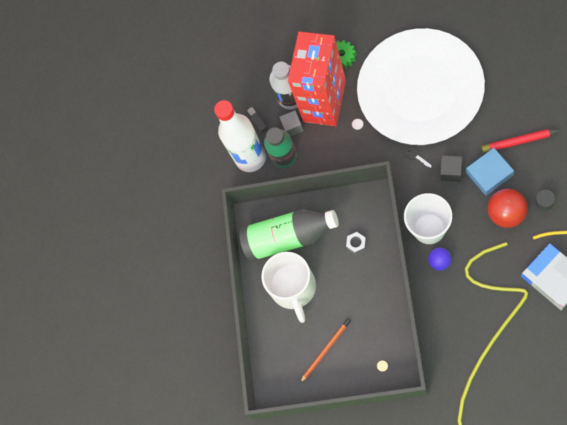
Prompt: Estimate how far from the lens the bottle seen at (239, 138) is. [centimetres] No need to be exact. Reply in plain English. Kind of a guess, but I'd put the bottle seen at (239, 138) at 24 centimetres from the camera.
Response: Relative to the camera, the bottle seen at (239, 138) sits at a depth of 177 centimetres.

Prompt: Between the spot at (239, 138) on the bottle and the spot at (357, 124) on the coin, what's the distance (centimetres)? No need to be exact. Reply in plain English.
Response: The segment joining the spot at (239, 138) on the bottle and the spot at (357, 124) on the coin has a length of 25 centimetres.

